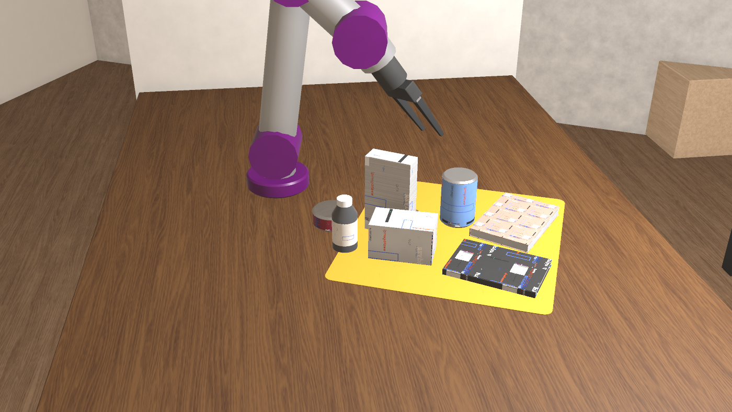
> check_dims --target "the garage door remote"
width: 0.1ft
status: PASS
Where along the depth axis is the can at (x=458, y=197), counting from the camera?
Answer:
Maybe 5.2ft.
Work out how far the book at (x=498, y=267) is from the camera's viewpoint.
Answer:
4.9ft.
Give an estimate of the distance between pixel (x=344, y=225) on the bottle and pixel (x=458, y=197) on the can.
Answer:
Estimated: 0.8ft.
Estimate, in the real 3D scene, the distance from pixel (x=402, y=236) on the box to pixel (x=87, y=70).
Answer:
Around 12.5ft.
